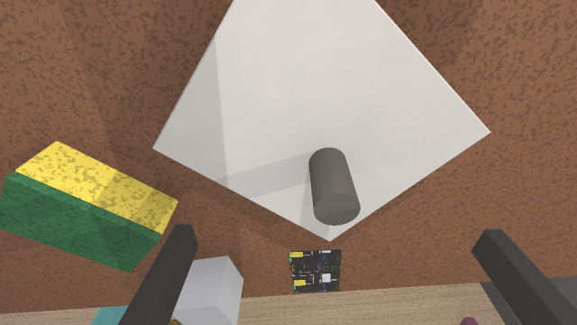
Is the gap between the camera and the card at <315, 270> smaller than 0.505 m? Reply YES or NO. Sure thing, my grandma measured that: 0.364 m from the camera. YES
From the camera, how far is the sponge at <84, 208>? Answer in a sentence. The distance between the lens and the sponge at <84, 208> is 0.209 m.
